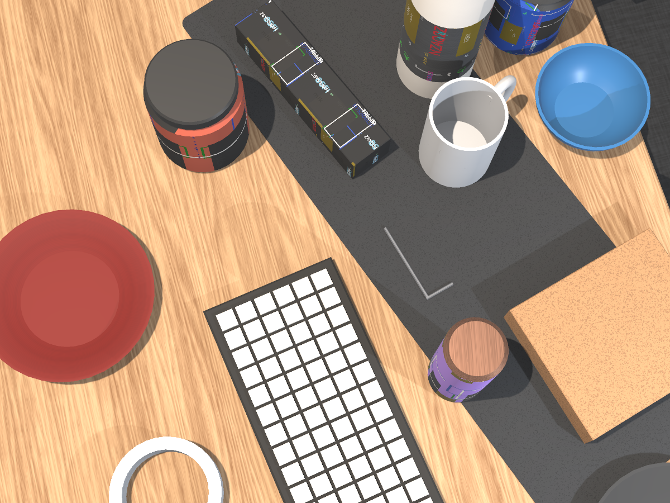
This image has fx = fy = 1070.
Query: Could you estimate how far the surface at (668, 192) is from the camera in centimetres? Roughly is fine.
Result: I'd estimate 184 centimetres.
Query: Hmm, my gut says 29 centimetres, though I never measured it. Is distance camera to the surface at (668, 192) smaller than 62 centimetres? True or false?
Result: false
